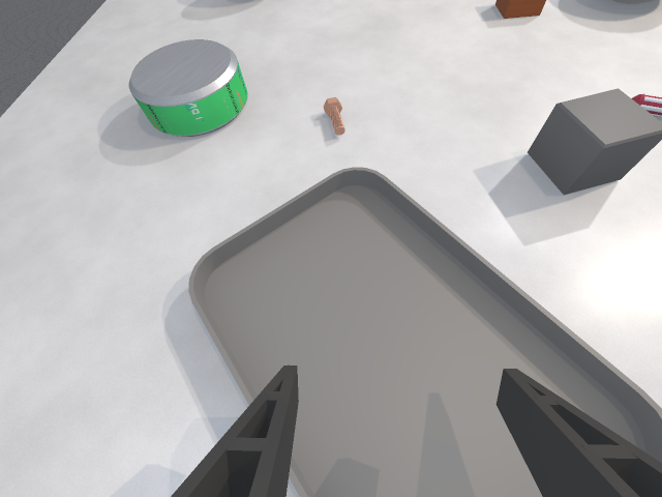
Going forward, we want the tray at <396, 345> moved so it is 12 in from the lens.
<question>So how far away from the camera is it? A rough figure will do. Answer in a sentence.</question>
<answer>The tray at <396, 345> has a depth from the camera of 6 in.</answer>
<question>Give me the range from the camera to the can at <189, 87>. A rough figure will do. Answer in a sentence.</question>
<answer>Relative to the camera, the can at <189, 87> sits at a depth of 9 in.</answer>
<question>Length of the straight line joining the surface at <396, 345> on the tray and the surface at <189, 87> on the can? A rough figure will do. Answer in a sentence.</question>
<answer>The segment joining the surface at <396, 345> on the tray and the surface at <189, 87> on the can has a length of 9 in.</answer>
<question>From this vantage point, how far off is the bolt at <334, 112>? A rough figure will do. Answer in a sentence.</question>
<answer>Measured from the camera, the bolt at <334, 112> is 10 in away.</answer>
